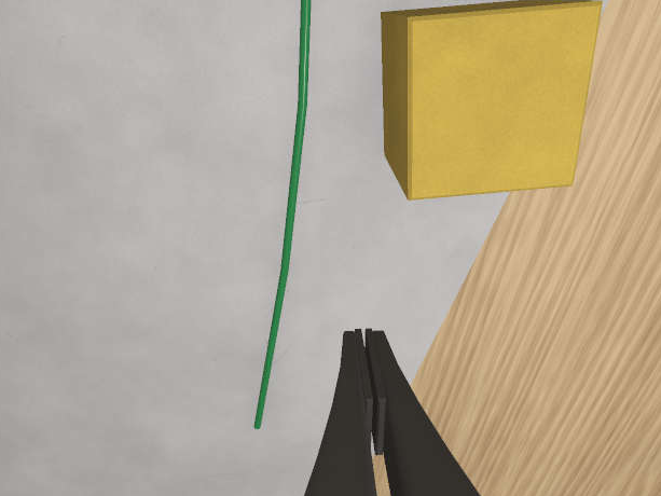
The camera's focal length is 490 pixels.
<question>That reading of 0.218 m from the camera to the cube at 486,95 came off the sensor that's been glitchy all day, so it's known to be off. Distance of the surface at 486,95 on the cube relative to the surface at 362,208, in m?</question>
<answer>Roughly 0.087 m</answer>
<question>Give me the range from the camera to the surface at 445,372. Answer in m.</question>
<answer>Roughly 0.276 m</answer>
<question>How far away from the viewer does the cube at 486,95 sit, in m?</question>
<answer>Roughly 0.15 m</answer>
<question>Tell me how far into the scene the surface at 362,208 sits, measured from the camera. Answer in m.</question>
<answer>Roughly 0.226 m</answer>
